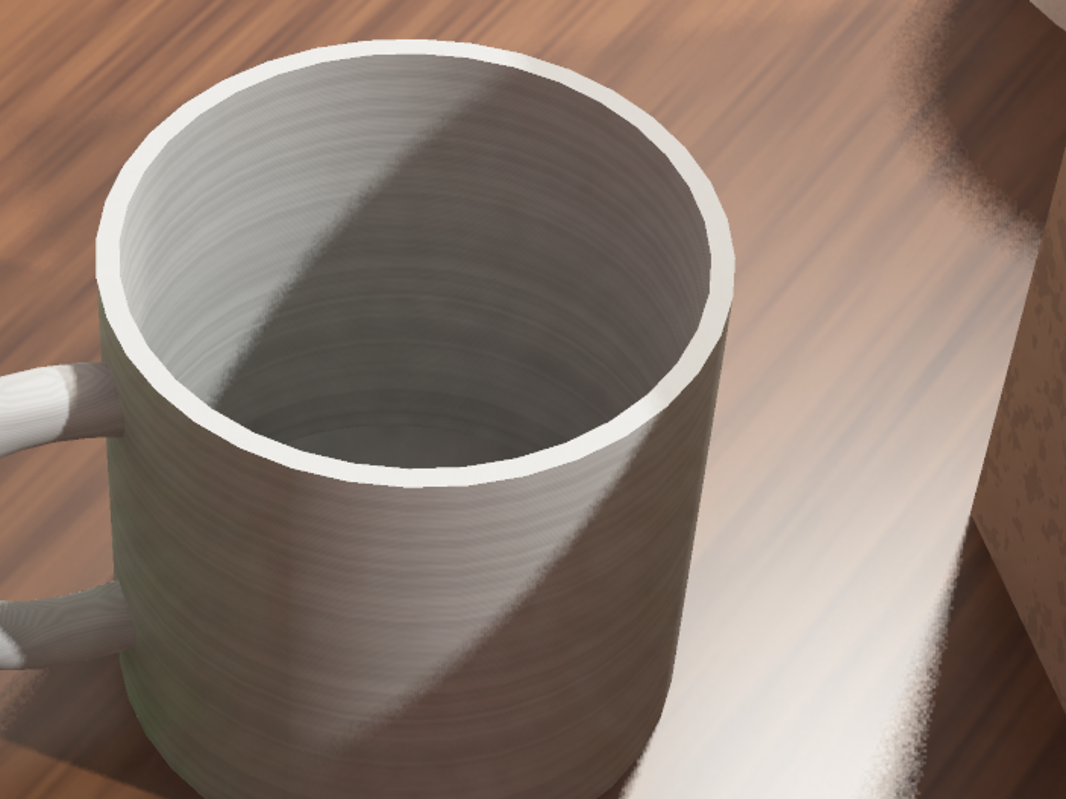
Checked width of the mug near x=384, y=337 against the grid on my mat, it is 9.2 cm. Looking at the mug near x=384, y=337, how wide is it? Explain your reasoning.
True span ≈ 9.2 cm (as stated)
So the width is 9.2 cm.
